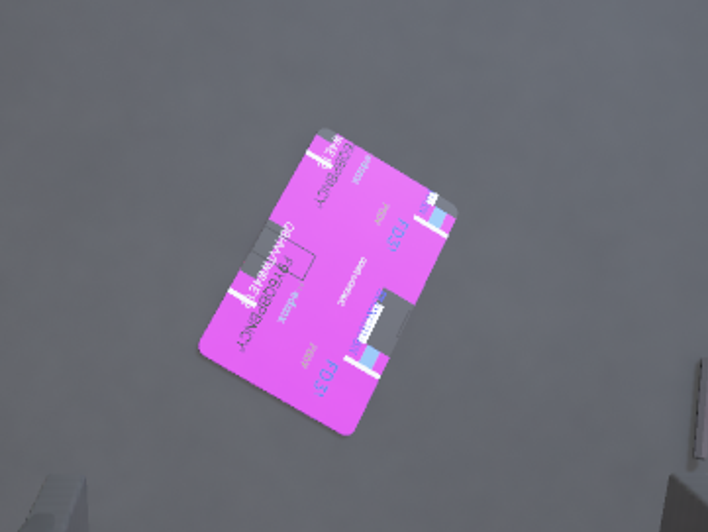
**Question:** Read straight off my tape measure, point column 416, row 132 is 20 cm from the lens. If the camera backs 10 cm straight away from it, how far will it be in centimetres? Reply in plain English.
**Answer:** That would be 30 cm.

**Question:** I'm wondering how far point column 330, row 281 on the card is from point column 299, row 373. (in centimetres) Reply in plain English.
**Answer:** Taking depth into account, point column 330, row 281 on the card and point column 299, row 373 are 2.3 cm apart.

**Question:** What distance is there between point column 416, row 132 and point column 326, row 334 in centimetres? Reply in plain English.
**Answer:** Between point column 416, row 132 and point column 326, row 334, the distance is 5.8 cm.

